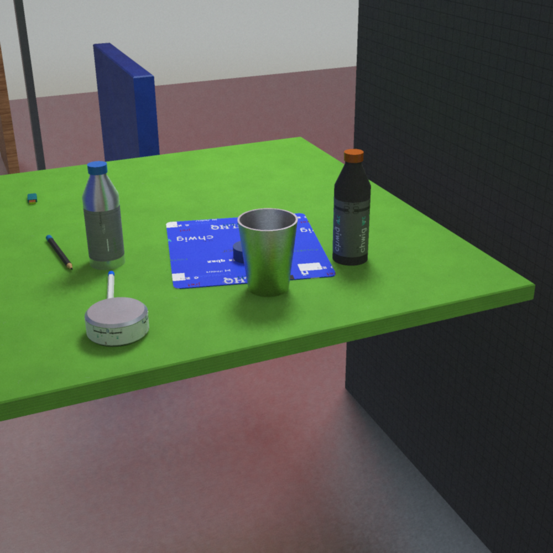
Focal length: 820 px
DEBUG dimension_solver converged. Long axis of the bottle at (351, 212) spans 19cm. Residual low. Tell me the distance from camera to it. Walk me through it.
Actual size ≈ 19.0 cm (from the question)
Endpoints: (349, 265), (353, 149)
Size in the image = √((353 - 349)² + (265 - 149)²) = 116 px
Distance = focal length · actual size / size in the image = 820 · 19.0 / 116 = 134.3 cm
